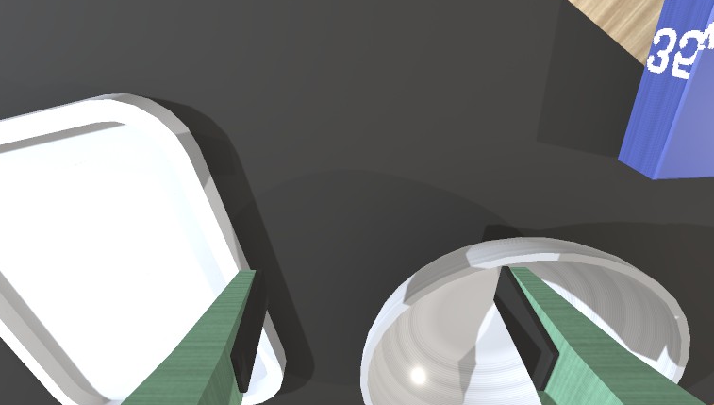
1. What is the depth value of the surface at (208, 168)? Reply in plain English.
I'd estimate 152 millimeters.
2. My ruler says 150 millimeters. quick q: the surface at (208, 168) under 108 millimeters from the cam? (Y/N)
N
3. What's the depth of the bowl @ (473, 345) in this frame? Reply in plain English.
193 millimeters.
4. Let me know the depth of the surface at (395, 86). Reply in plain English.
That's 135 millimeters.
